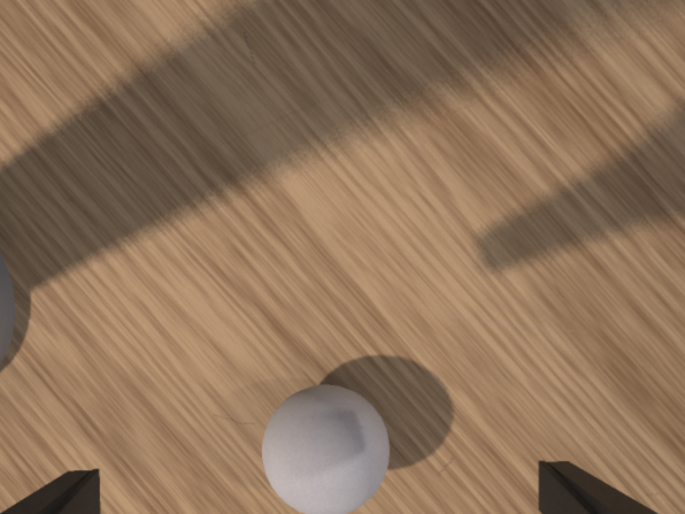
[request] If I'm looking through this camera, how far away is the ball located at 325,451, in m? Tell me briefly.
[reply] I'd estimate 0.22m.
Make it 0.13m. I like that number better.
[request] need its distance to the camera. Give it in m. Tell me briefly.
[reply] About 0.22m.
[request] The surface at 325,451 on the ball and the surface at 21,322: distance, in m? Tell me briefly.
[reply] roughly 0.147m
